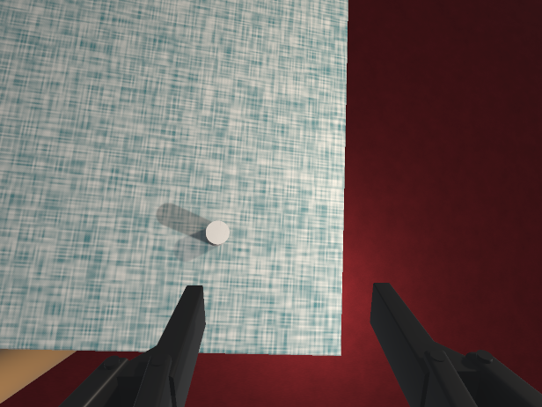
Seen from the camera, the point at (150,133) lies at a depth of 47 centimetres.
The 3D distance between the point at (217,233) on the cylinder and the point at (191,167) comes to 11 centimetres.
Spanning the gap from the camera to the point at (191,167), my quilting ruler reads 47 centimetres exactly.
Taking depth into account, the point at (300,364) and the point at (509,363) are 85 centimetres apart.
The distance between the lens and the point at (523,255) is 145 centimetres.
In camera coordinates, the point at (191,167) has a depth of 47 centimetres.
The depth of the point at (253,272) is 46 centimetres.
